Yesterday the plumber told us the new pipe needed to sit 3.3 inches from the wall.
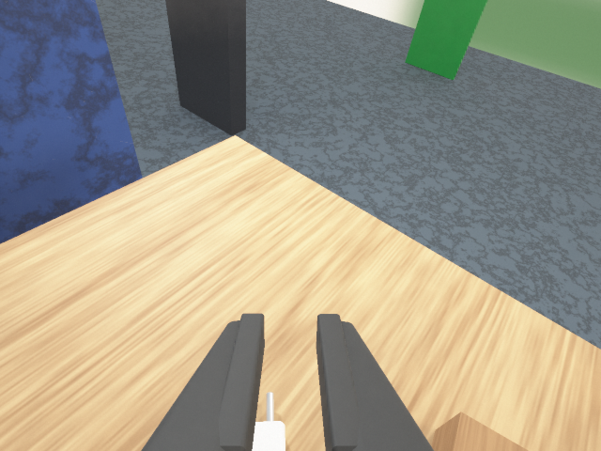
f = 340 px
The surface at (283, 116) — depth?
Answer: about 88.1 inches
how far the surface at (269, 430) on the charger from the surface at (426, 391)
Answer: about 4 inches
